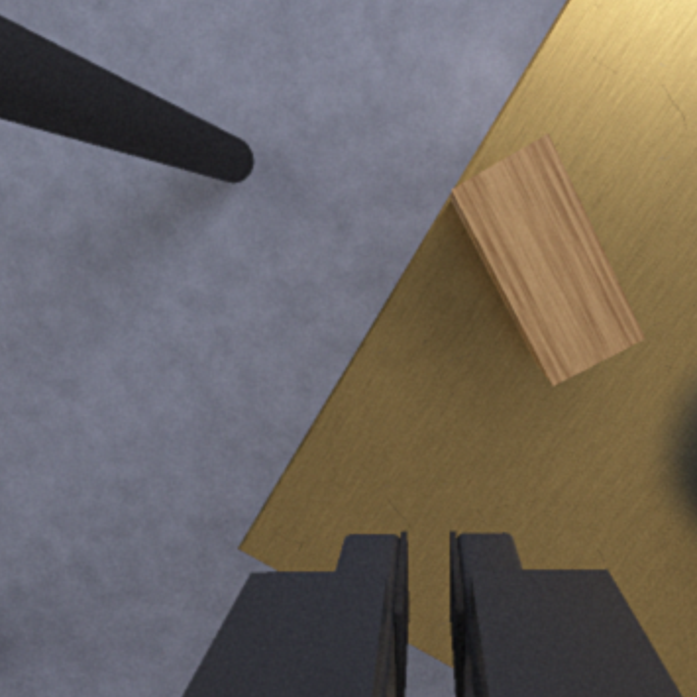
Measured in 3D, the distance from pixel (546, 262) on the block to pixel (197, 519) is 130.8 centimeters.
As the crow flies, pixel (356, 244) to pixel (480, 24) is 47.5 centimeters.
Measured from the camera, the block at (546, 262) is 26.3 centimeters away.
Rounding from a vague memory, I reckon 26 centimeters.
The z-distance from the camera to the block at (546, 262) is 26.3 centimeters.
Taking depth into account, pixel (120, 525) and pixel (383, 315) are 131.9 centimeters apart.
